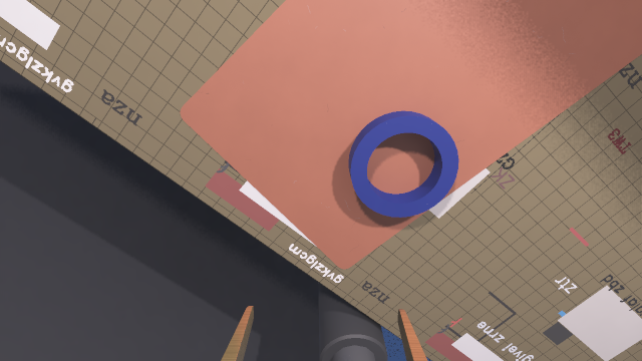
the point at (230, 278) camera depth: 847 millimeters.
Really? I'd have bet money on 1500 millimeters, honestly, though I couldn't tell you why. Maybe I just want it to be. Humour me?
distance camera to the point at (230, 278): 847 millimeters.
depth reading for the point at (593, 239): 416 millimeters.
